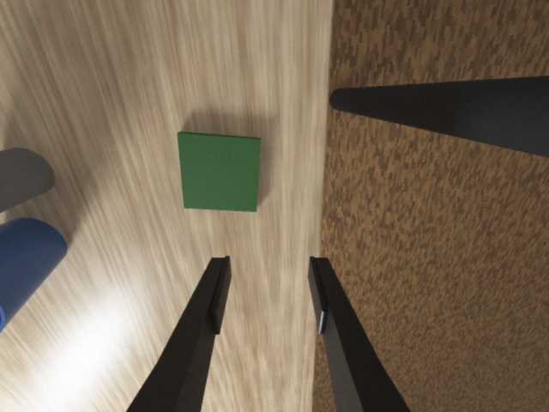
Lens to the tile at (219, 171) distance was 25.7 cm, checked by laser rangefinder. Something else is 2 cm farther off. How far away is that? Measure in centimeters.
27.7 cm
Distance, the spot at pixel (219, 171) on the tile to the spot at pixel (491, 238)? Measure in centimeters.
about 217 cm
